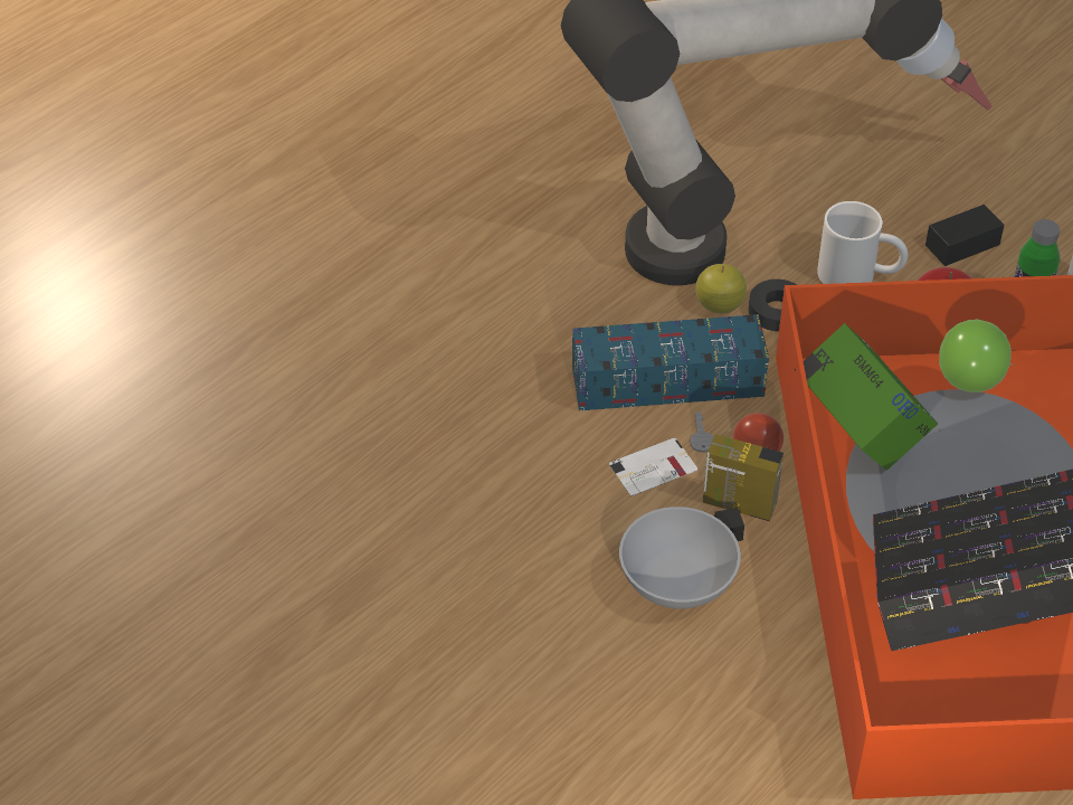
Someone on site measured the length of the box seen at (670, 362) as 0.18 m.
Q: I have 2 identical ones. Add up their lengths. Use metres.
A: 0.36 m
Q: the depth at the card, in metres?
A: 1.94 m
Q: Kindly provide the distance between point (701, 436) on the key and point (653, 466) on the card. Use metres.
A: 0.06 m
